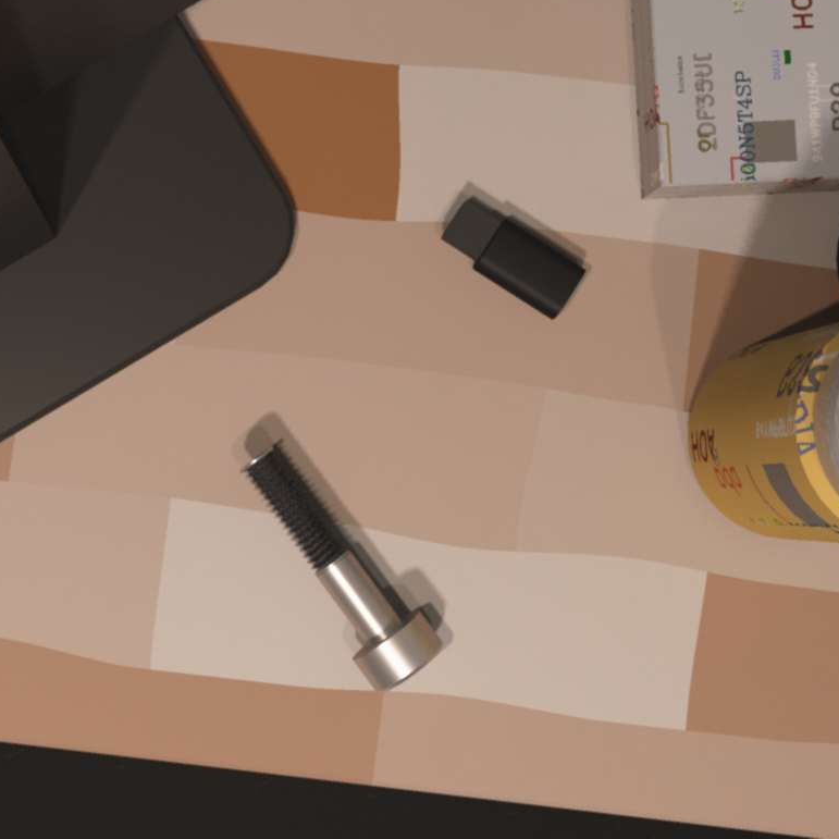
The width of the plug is 22 mm.
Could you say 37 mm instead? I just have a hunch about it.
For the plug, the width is 22 mm.
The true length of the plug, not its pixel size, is 52 mm.
